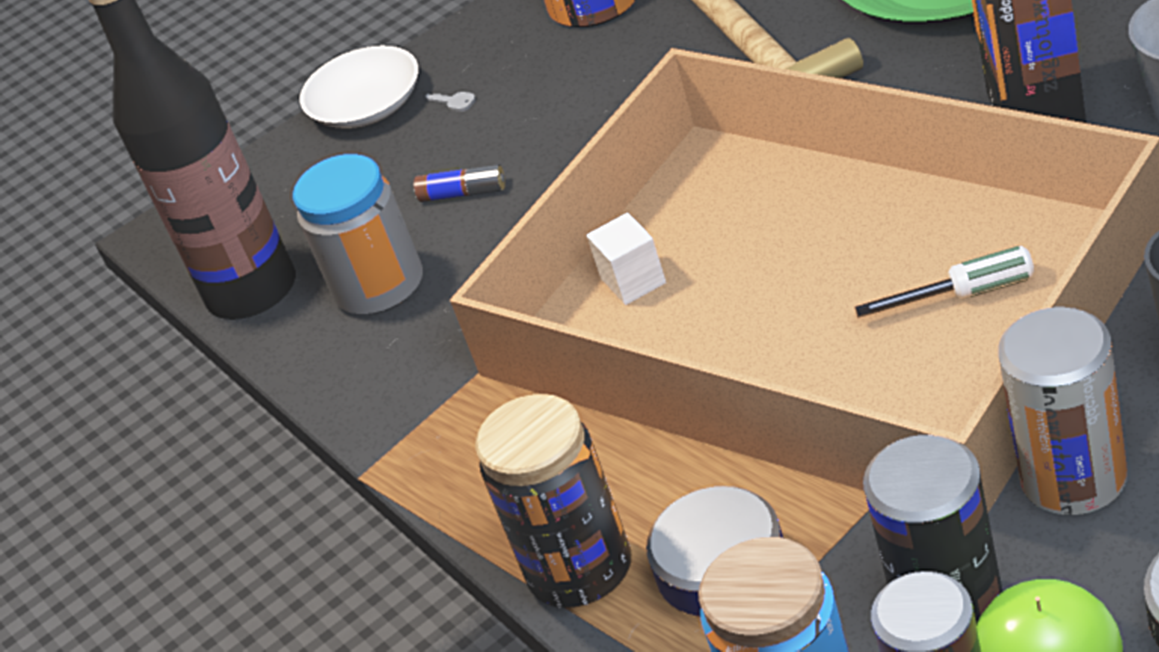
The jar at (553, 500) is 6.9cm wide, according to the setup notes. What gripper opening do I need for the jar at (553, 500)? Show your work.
Real size ≈ 6.9 cm (as stated)
No estimate is needed, so the answer is 6.9 cm.
